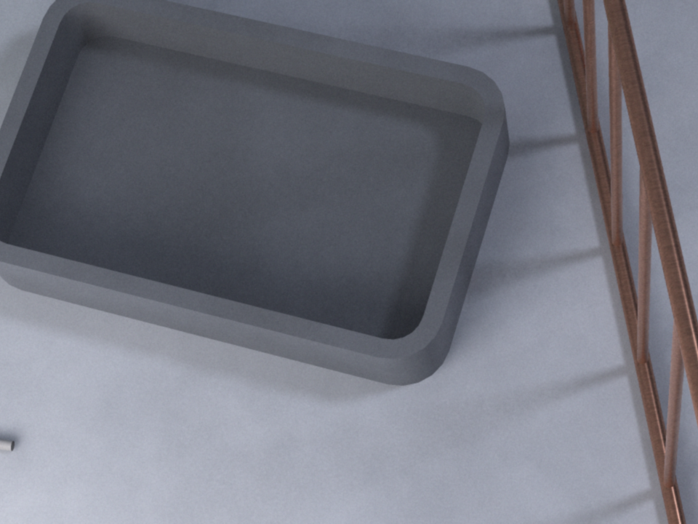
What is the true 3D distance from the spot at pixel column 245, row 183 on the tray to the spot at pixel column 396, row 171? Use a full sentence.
In the real scene, the spot at pixel column 245, row 183 on the tray and the spot at pixel column 396, row 171 are separated by 5.7 centimeters, point to point.
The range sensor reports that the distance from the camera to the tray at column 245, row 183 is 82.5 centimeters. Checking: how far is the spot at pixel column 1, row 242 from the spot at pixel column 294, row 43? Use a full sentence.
Measured point to point, the spot at pixel column 1, row 242 and the spot at pixel column 294, row 43 are 13.9 centimeters apart.
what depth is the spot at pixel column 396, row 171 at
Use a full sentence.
The distance between the lens and the spot at pixel column 396, row 171 is 81.9 centimeters.
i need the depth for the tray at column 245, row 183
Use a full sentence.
The camera depth at the tray at column 245, row 183 is 82.5 centimeters.
